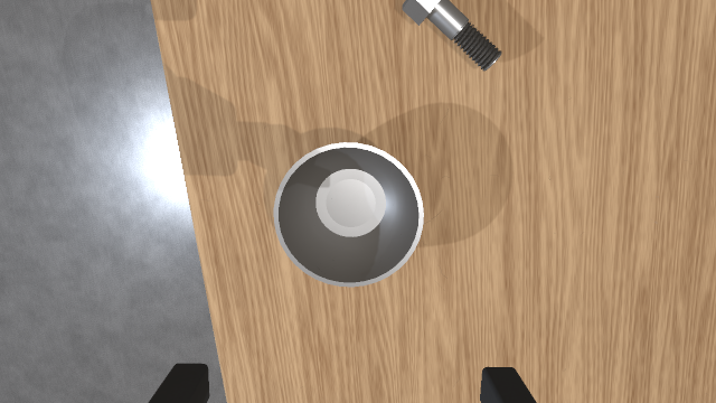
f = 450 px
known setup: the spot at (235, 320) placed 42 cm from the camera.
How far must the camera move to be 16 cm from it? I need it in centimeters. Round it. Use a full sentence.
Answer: That would be 26 cm.
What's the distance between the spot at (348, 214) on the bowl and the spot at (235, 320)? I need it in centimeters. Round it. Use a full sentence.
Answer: The direct distance between the spot at (348, 214) on the bowl and the spot at (235, 320) works out to 15 cm.
